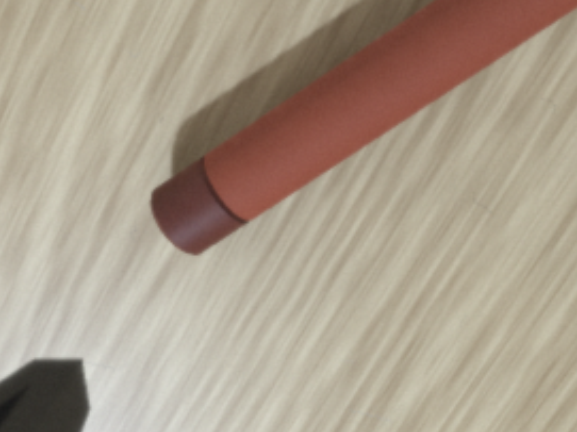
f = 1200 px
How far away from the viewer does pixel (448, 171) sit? 21.7 cm.
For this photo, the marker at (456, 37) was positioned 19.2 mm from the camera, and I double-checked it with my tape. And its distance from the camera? It looks closer to 19.2 cm, so I'd double-check that 19.2 mm.
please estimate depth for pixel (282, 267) 22.8 cm.
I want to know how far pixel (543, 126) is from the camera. 21.2 cm.
